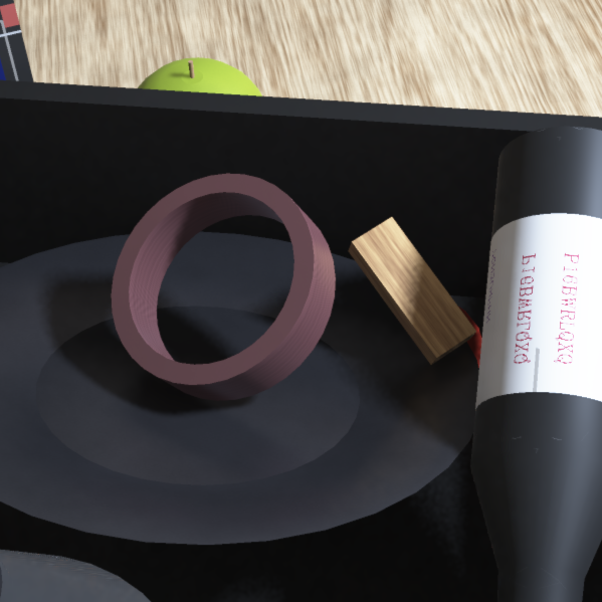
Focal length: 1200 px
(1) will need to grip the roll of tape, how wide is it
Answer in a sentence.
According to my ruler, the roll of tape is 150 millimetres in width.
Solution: Edge to edge, the roll of tape spans 150 millimetres.
